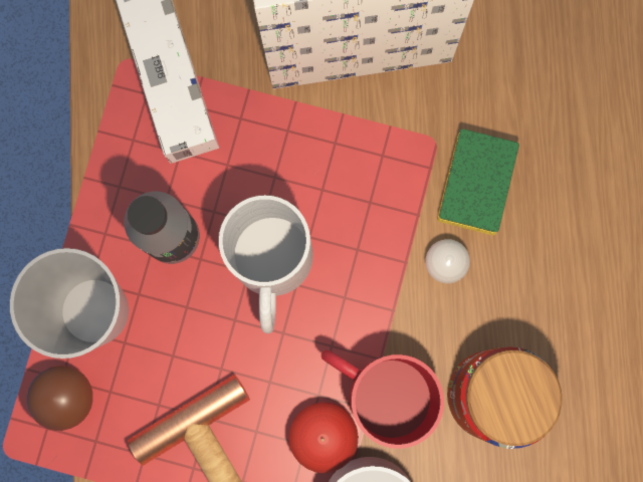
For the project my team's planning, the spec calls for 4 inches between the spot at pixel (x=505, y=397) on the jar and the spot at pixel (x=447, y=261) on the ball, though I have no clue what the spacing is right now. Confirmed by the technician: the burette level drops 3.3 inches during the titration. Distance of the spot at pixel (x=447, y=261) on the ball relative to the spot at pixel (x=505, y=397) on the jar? About 6 inches.
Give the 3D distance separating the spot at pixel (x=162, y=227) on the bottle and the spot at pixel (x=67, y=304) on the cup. About 6.5 inches.
